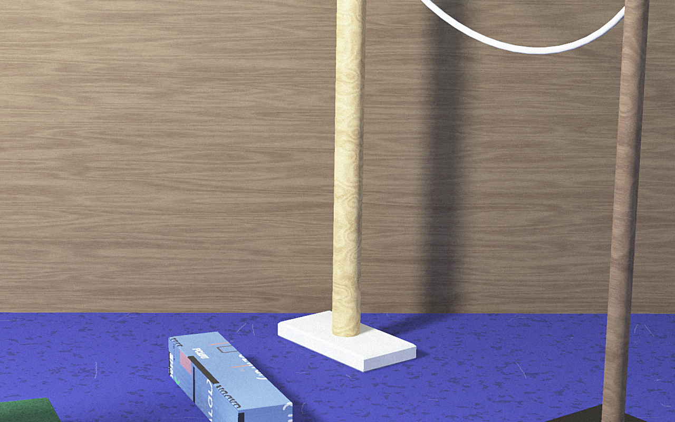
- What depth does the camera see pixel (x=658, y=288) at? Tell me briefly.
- The distance from the camera to pixel (x=658, y=288) is 1.77 metres.
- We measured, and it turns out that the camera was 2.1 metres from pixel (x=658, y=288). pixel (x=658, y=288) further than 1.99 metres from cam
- yep
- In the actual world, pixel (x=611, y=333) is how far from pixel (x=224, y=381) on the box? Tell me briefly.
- Pixel (x=224, y=381) on the box and pixel (x=611, y=333) are 0.38 metres apart.
